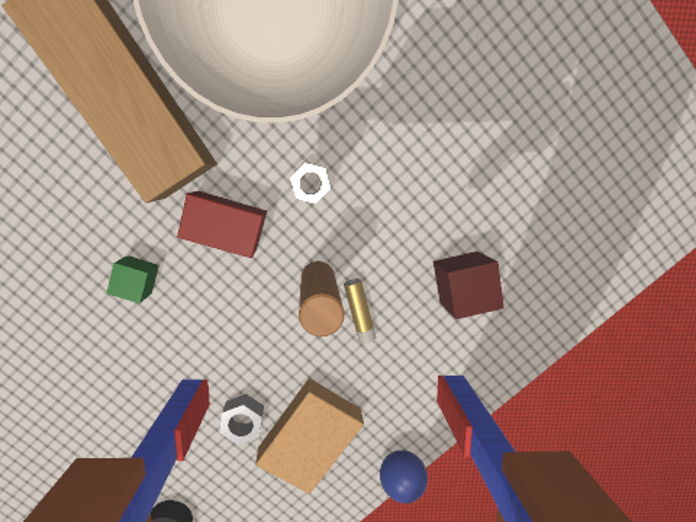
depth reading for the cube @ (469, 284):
299 mm
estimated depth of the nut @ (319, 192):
295 mm
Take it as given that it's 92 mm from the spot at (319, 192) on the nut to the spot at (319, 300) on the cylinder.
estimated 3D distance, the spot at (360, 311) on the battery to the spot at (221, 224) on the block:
122 mm
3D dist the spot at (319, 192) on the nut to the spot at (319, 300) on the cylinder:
92 mm
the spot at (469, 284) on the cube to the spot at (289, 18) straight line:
221 mm
